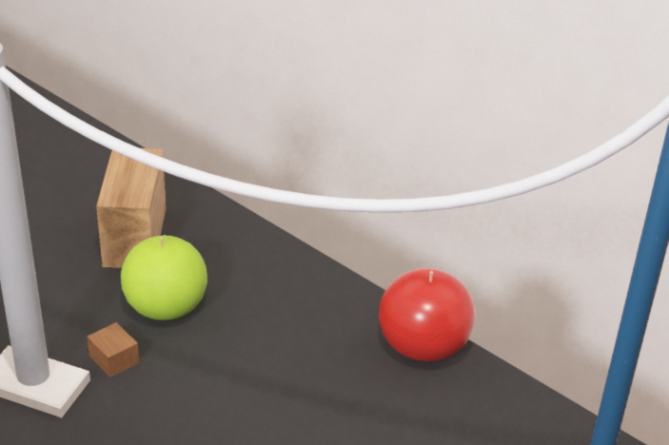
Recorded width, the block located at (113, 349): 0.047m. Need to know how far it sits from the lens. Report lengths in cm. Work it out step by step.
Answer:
Physical size ≈ 4.7 cm (from the question)
Opposite edges: (93, 359), (132, 339)
Size in the image = √((132 − 93)² + (359 − 339)²) = 44 px
Focal length ≈ 1230 px
Depth = focal length × physical size / size in the image = 1230 × 4.7 / 44 = 131.4 cm
